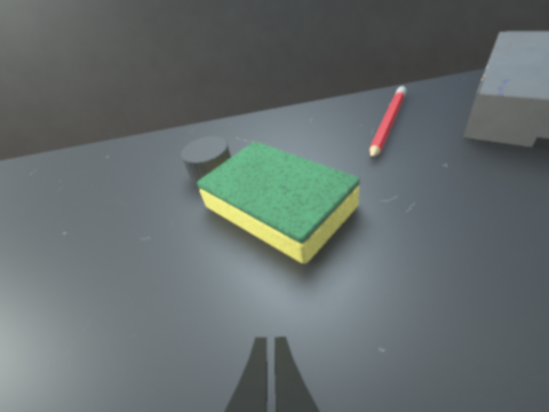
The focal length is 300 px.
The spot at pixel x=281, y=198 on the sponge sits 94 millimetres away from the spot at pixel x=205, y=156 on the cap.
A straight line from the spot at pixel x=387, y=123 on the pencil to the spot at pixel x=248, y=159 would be 137 millimetres long.
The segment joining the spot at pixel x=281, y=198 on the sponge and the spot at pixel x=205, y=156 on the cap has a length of 94 millimetres.
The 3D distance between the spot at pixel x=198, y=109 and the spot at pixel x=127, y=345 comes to 605 millimetres.
